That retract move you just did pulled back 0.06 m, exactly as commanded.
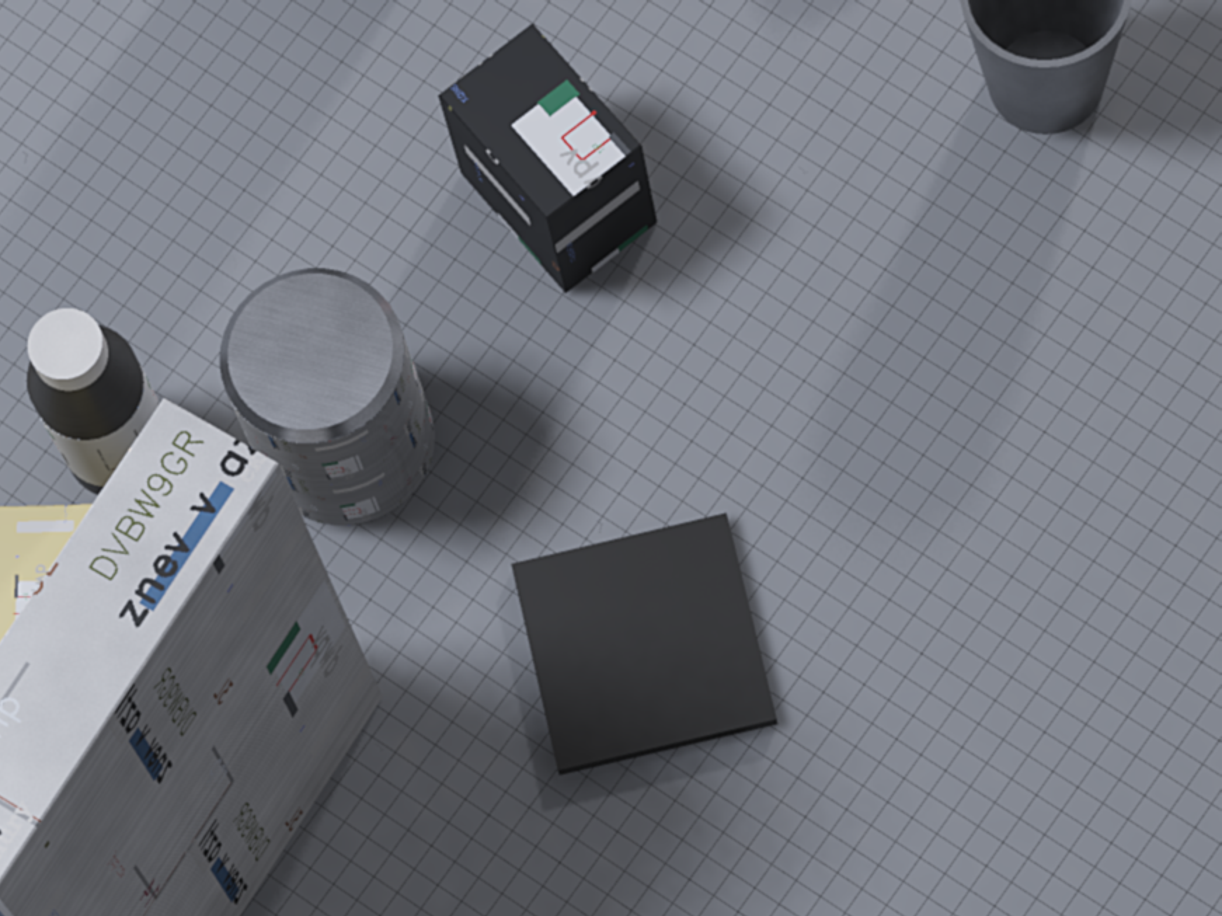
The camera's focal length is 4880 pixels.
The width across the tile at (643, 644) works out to 0.09 m.
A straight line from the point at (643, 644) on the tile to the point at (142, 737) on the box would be 0.3 m long.
